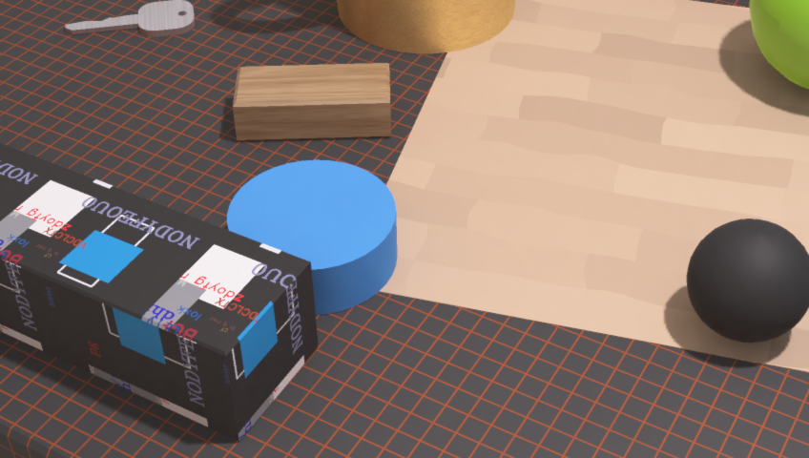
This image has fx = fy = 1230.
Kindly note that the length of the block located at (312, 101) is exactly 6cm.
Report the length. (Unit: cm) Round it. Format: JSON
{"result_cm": 6}

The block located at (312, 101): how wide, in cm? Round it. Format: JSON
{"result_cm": 3}

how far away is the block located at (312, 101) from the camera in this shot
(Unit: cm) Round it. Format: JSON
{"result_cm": 47}

